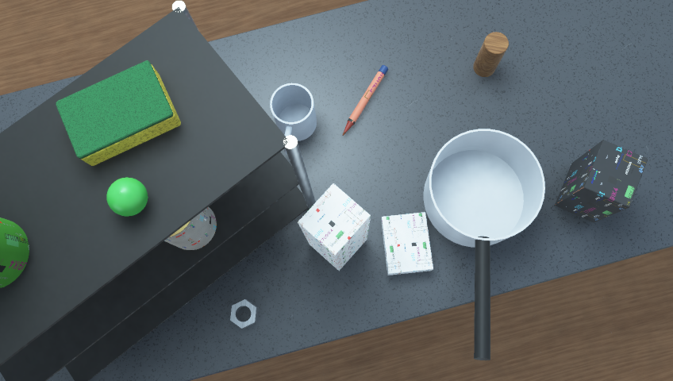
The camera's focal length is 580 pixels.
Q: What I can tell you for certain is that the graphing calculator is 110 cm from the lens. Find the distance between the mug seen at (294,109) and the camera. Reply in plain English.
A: The mug seen at (294,109) sits about 99.2 cm away.
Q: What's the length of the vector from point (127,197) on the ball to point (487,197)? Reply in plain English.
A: Around 58.5 cm, point to point.
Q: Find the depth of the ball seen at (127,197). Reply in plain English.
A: 57.9 cm from the camera.
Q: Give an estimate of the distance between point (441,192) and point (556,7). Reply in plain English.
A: It comes to 39.8 cm.
